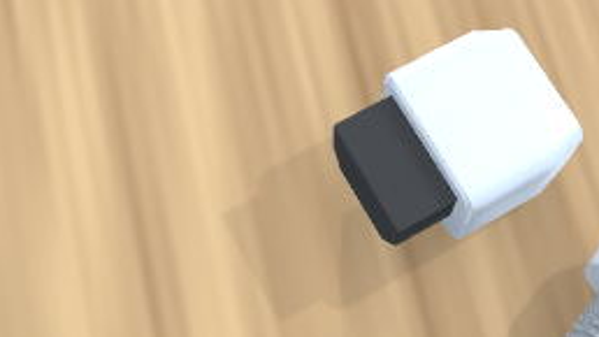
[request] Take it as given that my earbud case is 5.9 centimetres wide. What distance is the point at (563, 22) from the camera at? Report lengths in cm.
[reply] 16.5cm from the camera.
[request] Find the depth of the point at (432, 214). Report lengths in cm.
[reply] The depth is 13.8cm.
